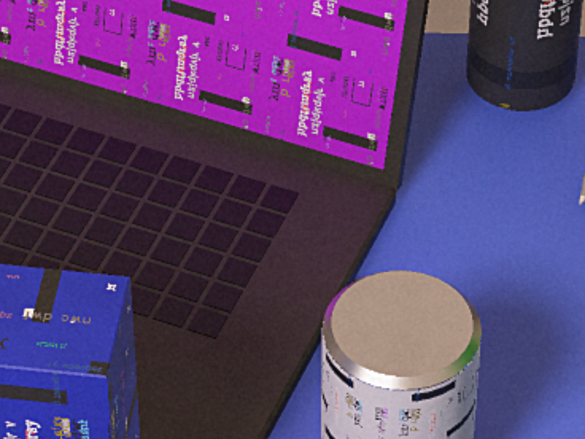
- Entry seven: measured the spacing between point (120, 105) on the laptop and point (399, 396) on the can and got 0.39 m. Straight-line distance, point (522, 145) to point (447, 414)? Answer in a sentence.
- The straight-line distance between point (522, 145) and point (447, 414) is 0.33 m.
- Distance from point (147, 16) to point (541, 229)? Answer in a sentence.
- The vector from point (541, 229) to point (147, 16) has a length of 0.28 m.
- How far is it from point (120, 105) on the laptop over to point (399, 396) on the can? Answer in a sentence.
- As the crow flies, point (120, 105) on the laptop to point (399, 396) on the can is 0.39 m.
